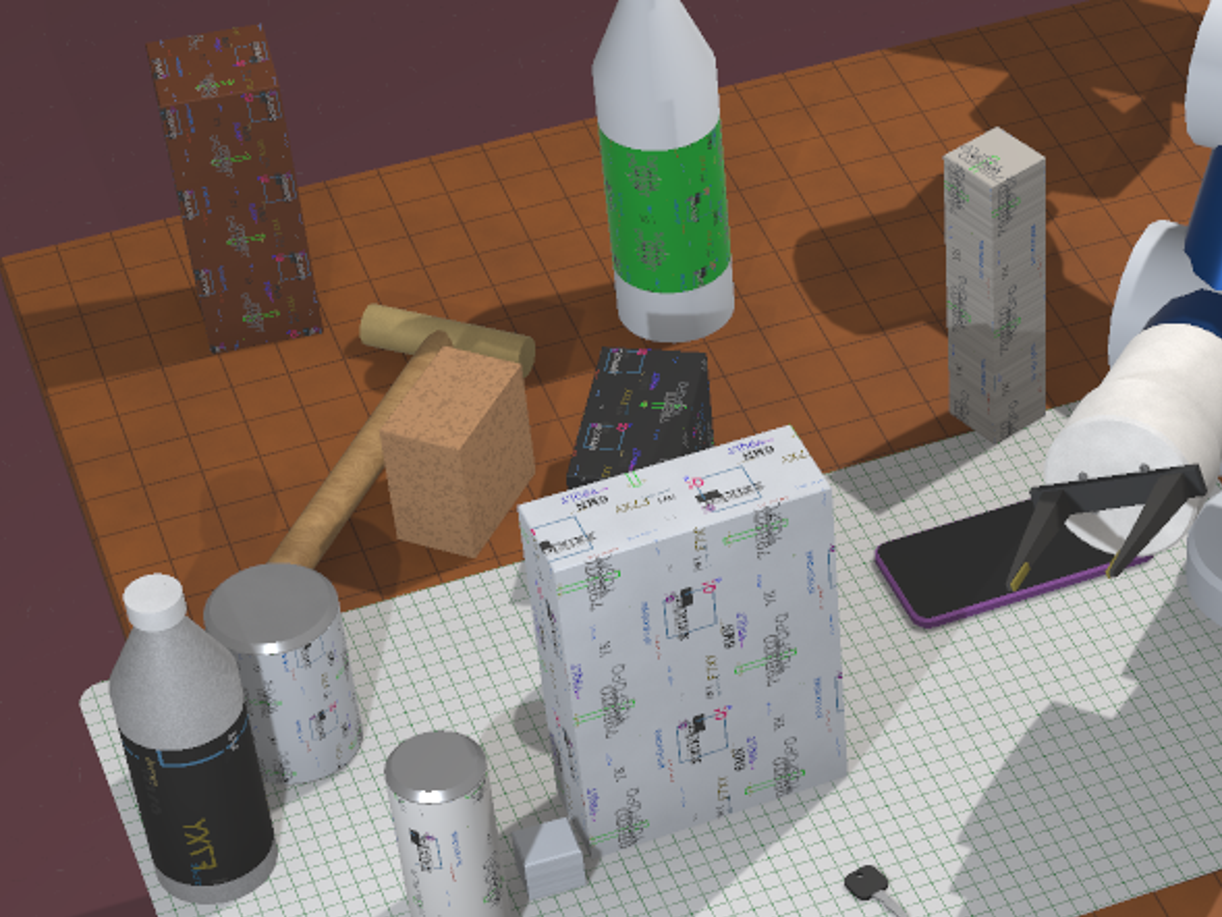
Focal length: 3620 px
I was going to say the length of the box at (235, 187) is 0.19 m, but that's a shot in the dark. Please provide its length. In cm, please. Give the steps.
Depth ≈ 228.1 cm
Edge pixels: (205, 33), (267, 342)
Apparent span = √((267 - 205)² + (342 - 33)²) = 315 px
Physical span = depth · apparent span / focal length = 228.1 · 315 / 3620 = 19.8 cm
